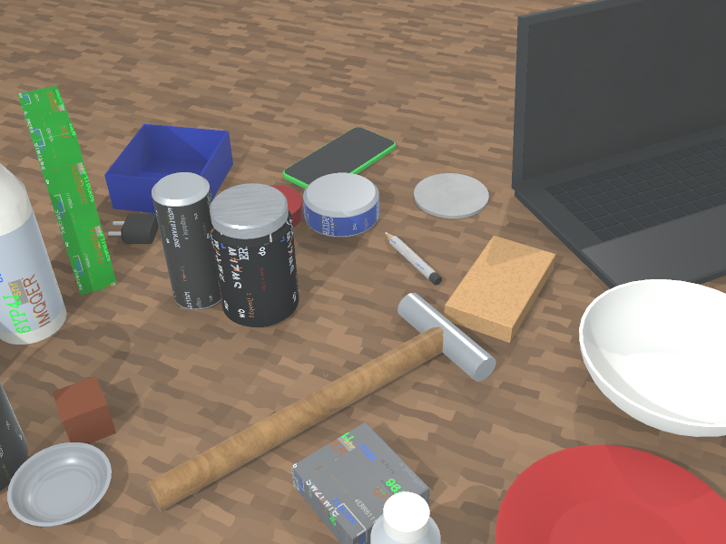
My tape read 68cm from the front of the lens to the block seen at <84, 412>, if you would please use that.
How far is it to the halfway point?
34cm.
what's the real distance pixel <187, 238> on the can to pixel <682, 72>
61.6cm.
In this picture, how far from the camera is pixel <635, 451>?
66.2cm.
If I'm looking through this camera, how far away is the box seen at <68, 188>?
77.2cm.
